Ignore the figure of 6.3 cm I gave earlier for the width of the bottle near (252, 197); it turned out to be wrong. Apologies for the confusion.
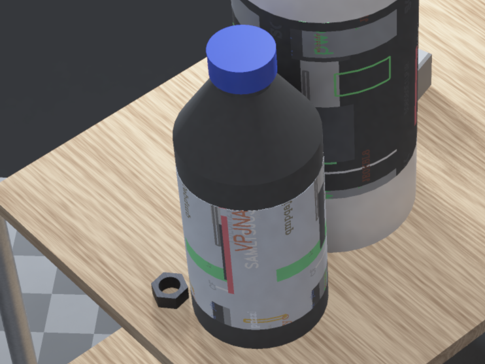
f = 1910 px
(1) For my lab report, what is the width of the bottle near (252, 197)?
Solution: ~6.6 cm
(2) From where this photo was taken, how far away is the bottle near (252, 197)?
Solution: ~84.3 cm
